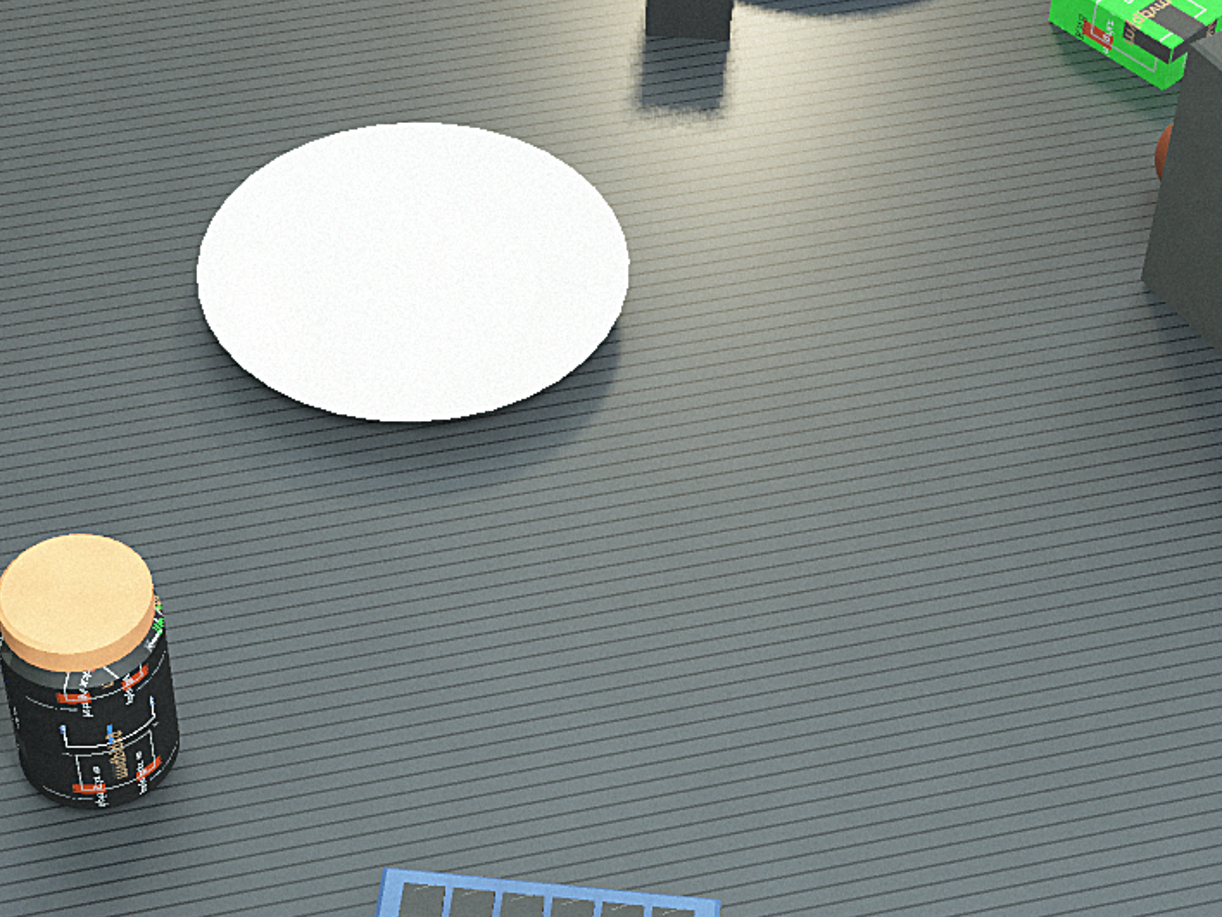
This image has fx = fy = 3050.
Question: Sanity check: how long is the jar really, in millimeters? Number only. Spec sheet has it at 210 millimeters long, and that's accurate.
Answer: 210

